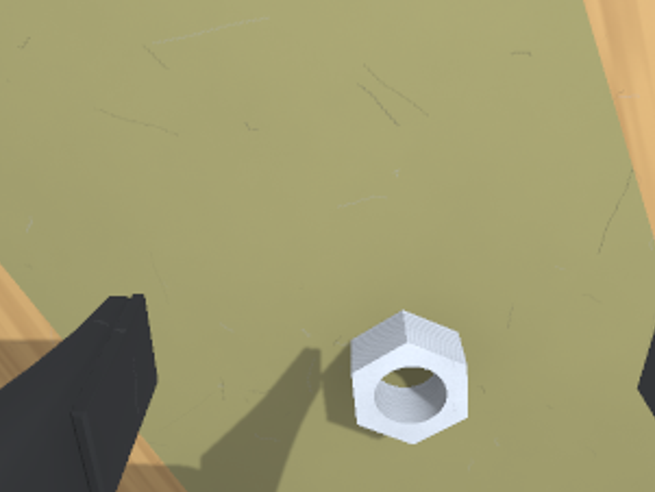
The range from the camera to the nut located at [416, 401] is 24 centimeters.
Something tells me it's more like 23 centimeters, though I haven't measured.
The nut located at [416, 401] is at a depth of 24 centimeters.
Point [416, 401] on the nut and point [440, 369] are 3 centimeters apart.
